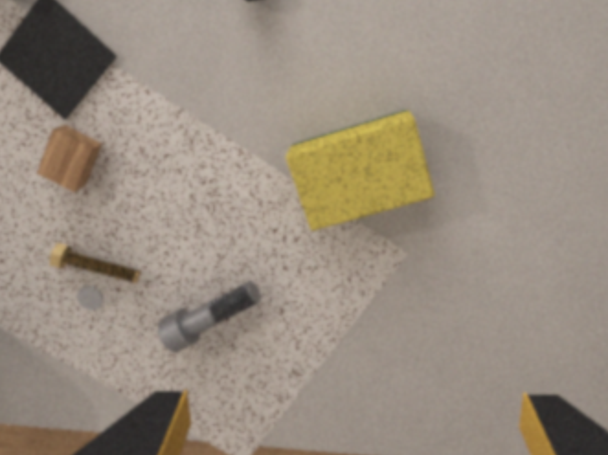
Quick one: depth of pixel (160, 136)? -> 16.4in
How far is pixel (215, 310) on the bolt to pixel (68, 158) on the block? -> 6.3in
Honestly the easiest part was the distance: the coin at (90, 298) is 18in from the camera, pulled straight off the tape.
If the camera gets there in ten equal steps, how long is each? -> 1.8in
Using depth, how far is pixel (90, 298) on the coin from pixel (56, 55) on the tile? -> 7.6in
